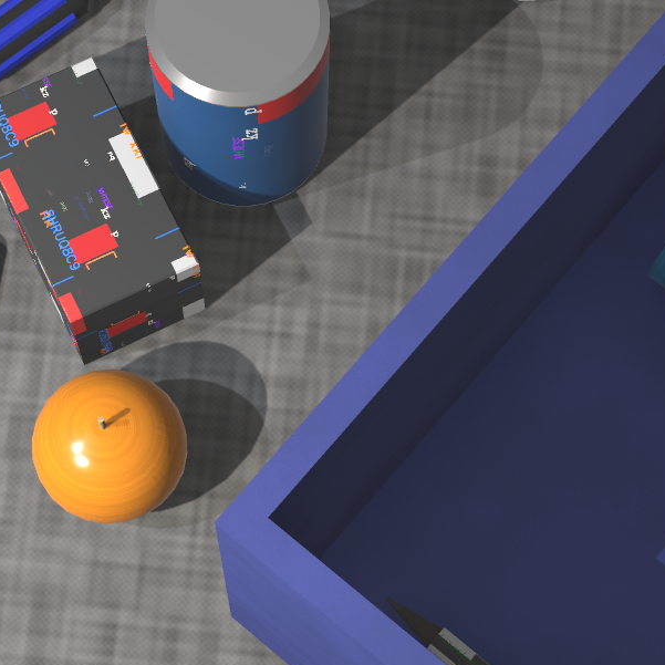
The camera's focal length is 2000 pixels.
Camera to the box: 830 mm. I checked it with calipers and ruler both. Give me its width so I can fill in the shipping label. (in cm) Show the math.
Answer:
Depth ≈ 83.0 cm (as stated)
Edge pixels: (24, 240), (153, 177)
Size in the image = √((153 - 24)² + (240 - 177)²) = 144 px
Physical size = depth × size in the image / focal length = 83.0 × 144 / 2000 = 6.0 cm
